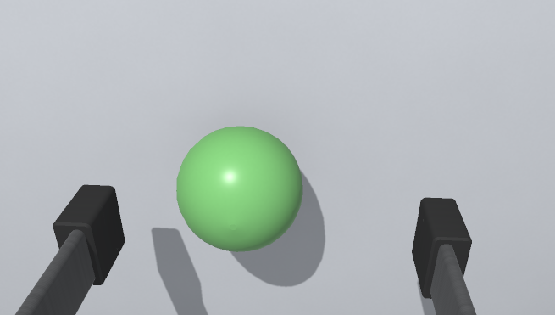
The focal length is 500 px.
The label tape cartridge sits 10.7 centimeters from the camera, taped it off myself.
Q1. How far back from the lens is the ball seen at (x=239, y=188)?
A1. 11.8 centimeters

